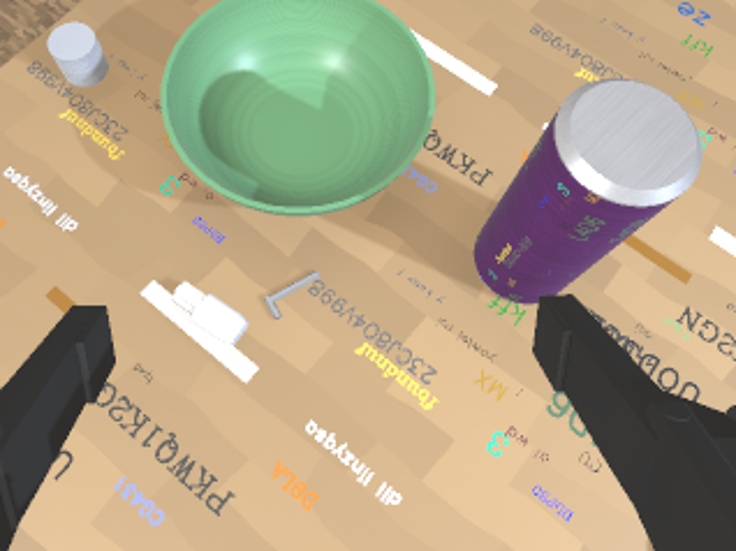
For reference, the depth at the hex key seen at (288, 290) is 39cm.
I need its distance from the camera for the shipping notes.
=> 39cm
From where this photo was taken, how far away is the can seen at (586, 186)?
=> ~26cm
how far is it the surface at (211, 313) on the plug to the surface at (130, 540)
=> ~13cm
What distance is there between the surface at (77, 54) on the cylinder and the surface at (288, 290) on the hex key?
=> ~21cm
